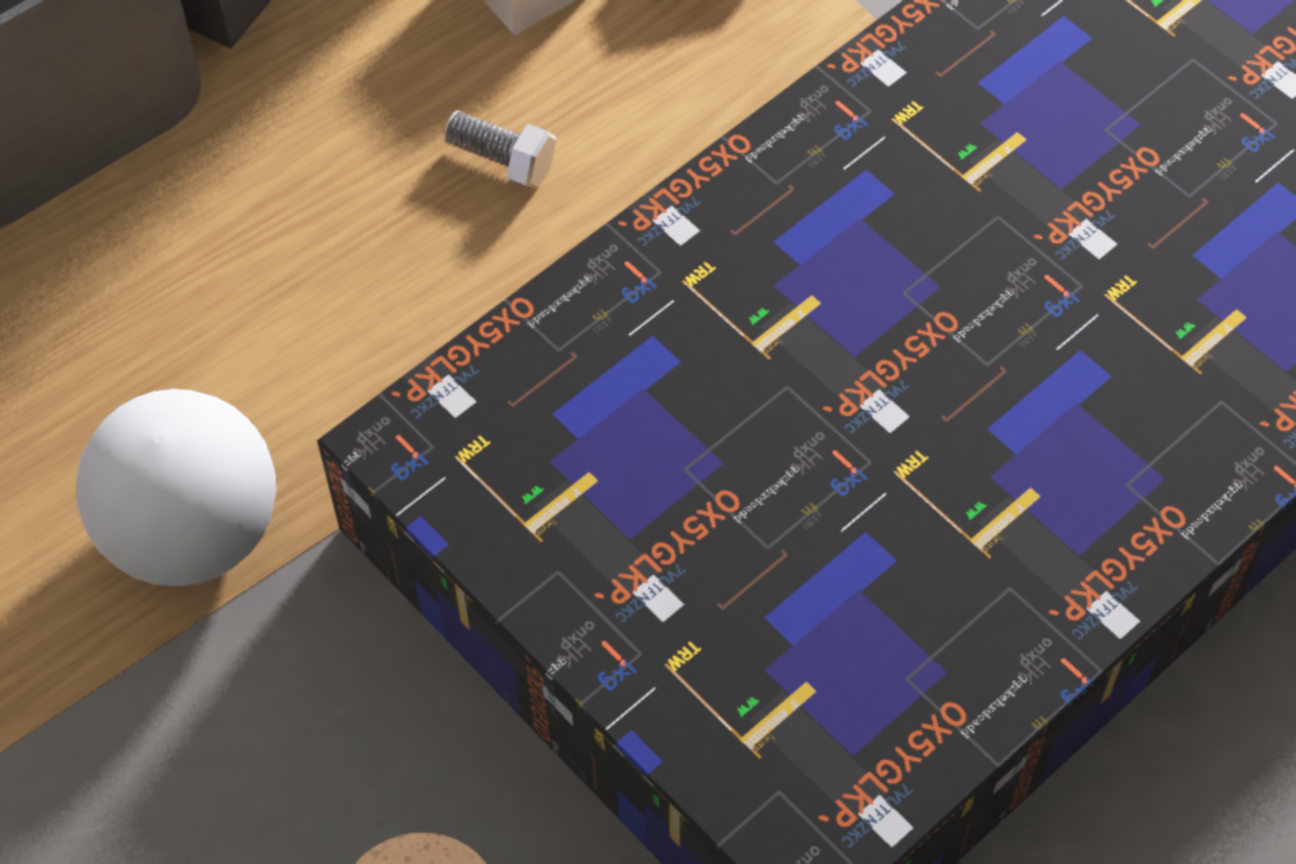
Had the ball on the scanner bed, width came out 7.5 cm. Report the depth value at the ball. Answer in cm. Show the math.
True size: about 7.5 cm, as given
Edge pixels: (77, 488), (274, 488)
Size in pixels = 274 - 77 = 197 px
Focal length: about 2450 px
Depth = focal length * true size / size in pixels = 2450 * 7.5 / 197 = 93.3 cm
